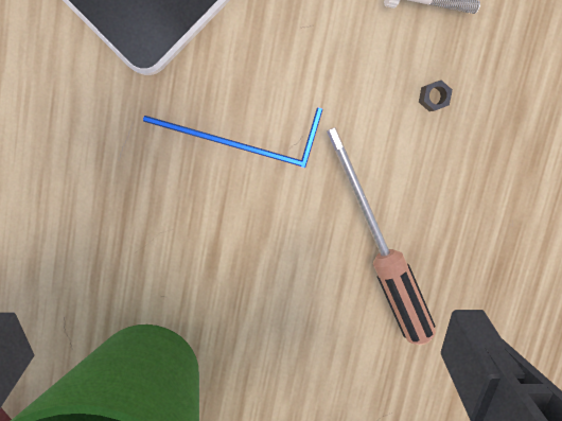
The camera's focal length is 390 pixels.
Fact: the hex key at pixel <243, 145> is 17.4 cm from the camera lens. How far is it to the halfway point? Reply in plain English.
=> It works out to 8.7 cm.
